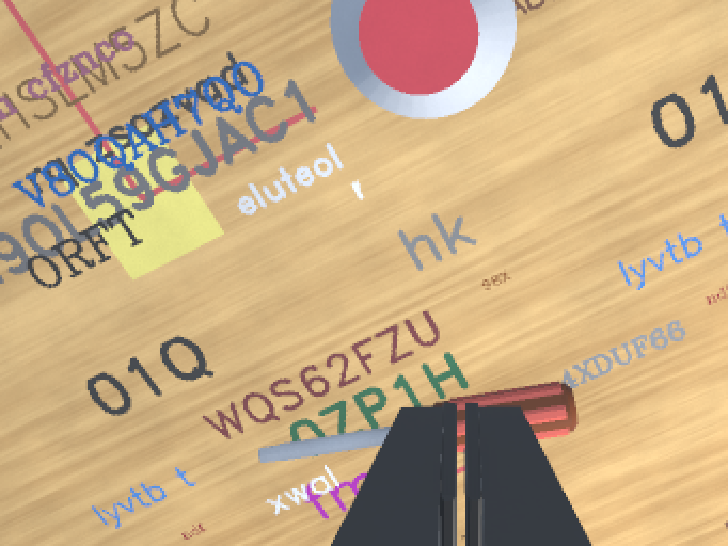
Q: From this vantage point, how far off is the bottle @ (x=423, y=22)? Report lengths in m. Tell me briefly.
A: Measured from the camera, the bottle @ (x=423, y=22) is 0.183 metres away.
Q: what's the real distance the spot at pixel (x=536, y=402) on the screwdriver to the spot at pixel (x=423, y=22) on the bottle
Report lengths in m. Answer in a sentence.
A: The straight-line distance between the spot at pixel (x=536, y=402) on the screwdriver and the spot at pixel (x=423, y=22) on the bottle is 0.206 metres.
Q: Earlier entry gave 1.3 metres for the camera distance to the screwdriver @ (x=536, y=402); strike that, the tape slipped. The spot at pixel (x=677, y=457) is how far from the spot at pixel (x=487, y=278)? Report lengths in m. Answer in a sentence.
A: Measured point to point, the spot at pixel (x=487, y=278) and the spot at pixel (x=677, y=457) are 0.139 metres apart.
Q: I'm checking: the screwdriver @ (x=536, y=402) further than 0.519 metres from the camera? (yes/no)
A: no
